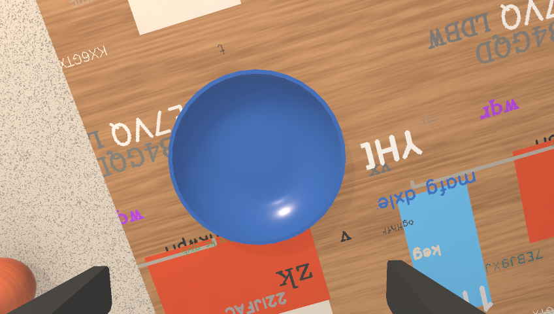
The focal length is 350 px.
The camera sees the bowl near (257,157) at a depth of 29.1 cm.
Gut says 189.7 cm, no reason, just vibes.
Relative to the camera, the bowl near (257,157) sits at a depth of 29.1 cm.
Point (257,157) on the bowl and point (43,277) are 21.7 cm apart.
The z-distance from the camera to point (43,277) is 31 cm.
